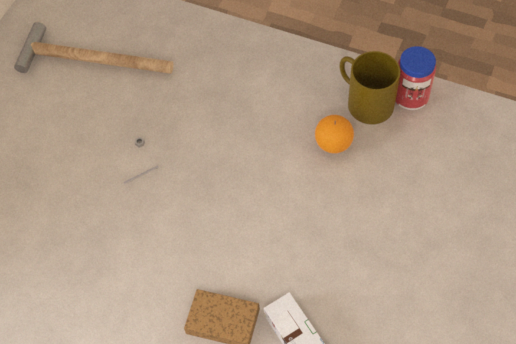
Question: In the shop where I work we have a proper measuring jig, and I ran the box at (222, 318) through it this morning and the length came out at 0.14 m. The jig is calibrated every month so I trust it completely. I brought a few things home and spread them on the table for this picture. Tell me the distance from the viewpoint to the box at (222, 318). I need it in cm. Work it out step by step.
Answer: Real span = 14.0 cm (given)
Edges: (189, 310), (254, 326)
Span in the image = √((254 - 189)² + (326 - 310)²) = 67 px
Focal length ≈ 810 px
Depth = focal length × real span / span in the image = 810 × 14.0 / 67 = 169.3 cm
